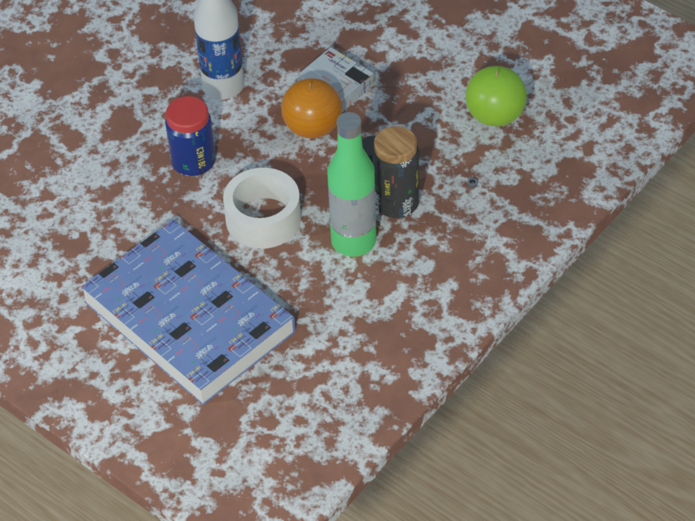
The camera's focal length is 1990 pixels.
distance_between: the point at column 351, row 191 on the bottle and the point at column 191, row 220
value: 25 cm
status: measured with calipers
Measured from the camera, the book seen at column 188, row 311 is 240 cm away.
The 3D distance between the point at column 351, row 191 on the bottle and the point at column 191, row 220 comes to 25 cm.
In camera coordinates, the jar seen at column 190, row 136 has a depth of 251 cm.
